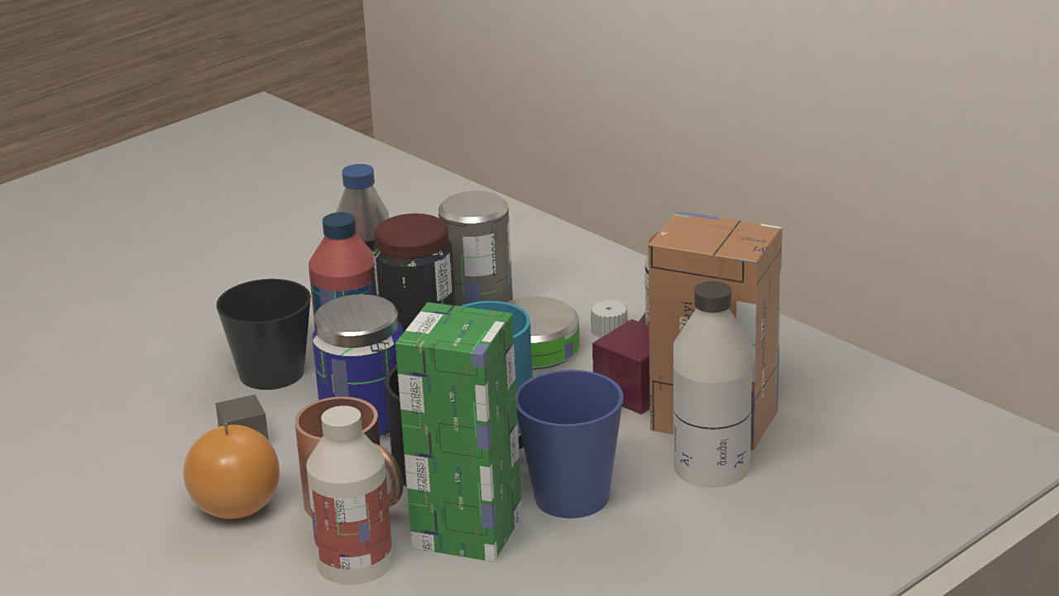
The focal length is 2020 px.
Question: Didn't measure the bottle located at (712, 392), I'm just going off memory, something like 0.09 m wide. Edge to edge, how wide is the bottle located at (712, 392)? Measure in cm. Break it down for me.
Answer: Distance ≈ 164.4 cm
Endpoints: (673, 384), (750, 384)
Size in the image = 750 − 673 = 77 px
Physical size = distance × size in the image / focal length = 164.4 × 77 / 2020 = 6.3 cm
